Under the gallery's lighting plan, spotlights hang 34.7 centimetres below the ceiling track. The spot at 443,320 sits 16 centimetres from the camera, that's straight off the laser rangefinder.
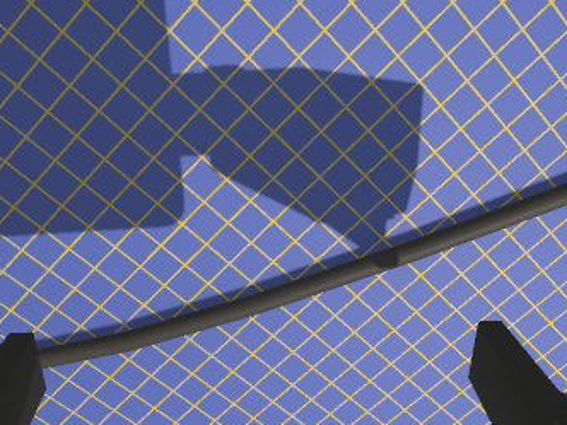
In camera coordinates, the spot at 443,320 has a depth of 16 centimetres.
